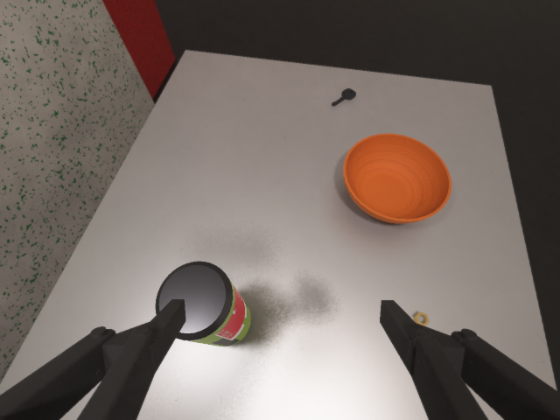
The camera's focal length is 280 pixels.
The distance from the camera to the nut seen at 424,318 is 0.31 metres.
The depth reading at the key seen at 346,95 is 0.47 metres.
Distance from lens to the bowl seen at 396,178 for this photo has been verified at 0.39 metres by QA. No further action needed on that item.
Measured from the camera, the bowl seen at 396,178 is 0.39 metres away.
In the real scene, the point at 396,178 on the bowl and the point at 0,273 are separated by 0.57 metres, point to point.
